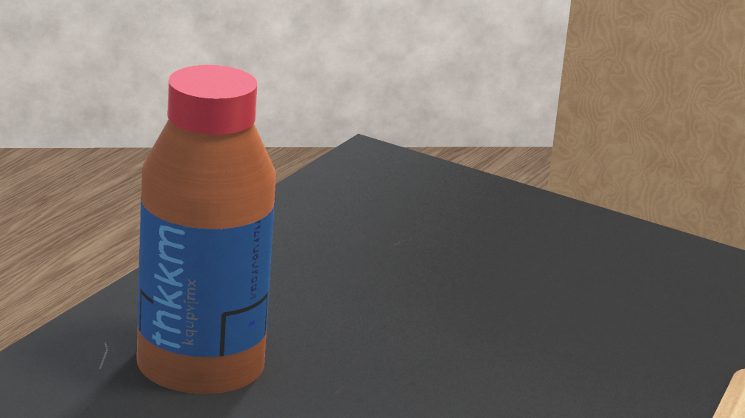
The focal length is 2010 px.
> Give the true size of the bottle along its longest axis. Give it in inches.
roughly 4.5 inches
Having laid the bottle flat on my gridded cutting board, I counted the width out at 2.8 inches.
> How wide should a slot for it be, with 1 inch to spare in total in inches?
3.8 inches
